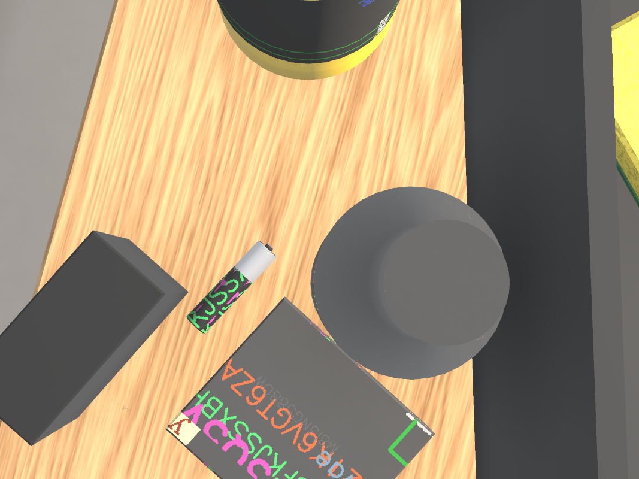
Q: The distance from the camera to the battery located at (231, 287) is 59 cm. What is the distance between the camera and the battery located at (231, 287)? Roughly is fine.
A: The camera is 59 cm from the battery located at (231, 287).
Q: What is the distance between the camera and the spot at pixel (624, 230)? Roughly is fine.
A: 60 cm from the camera.
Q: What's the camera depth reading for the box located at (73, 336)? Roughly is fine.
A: It's 49 cm away.
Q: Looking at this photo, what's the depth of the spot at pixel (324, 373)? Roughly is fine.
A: That's 57 cm.
